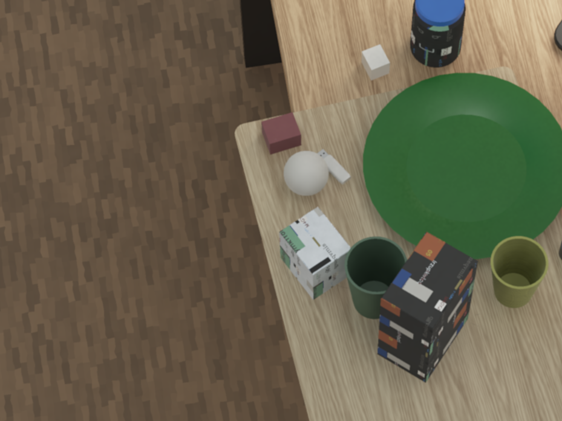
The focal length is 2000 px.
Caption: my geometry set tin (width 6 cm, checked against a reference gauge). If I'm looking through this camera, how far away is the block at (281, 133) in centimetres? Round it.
254
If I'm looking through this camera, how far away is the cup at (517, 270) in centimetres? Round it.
248
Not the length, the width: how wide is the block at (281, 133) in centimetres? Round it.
5
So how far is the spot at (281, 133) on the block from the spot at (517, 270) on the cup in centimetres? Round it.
35
